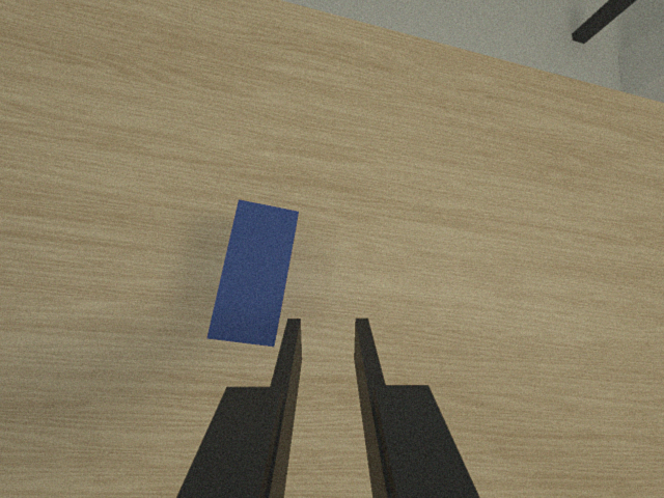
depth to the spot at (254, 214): 16 cm
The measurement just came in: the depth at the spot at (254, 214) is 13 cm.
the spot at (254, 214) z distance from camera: 13 cm
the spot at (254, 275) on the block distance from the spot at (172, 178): 9 cm
